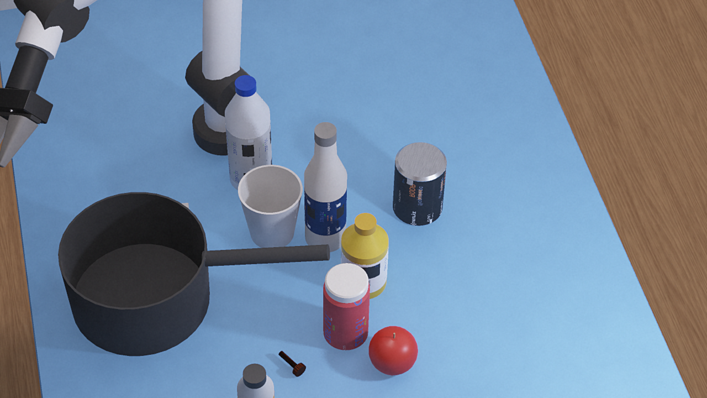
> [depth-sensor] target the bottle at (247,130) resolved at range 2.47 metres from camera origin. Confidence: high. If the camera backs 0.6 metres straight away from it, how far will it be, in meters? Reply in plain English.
Going by the figure you gave, it's 3.07 metres.
